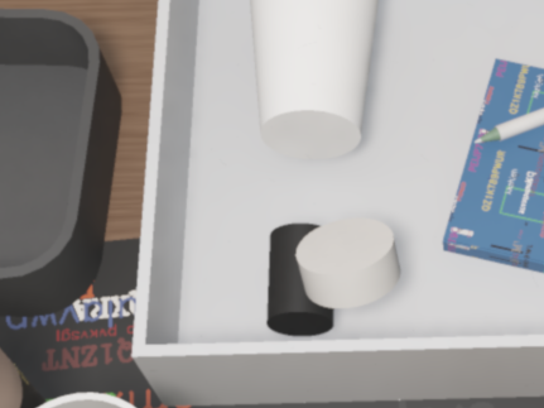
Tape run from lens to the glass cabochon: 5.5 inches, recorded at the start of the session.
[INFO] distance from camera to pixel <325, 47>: 31.3 inches
